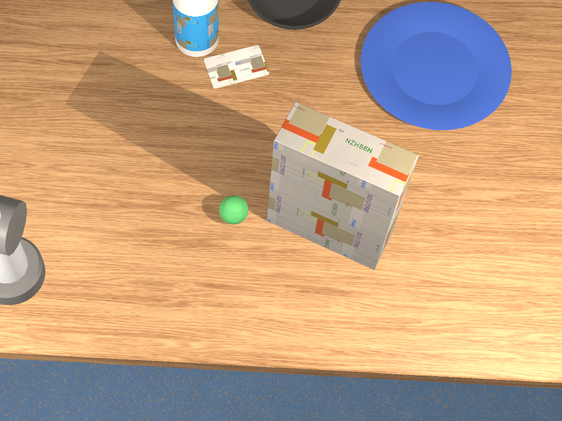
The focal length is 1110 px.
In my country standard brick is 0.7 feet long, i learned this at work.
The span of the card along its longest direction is 0.3 feet.
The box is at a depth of 4.4 feet.
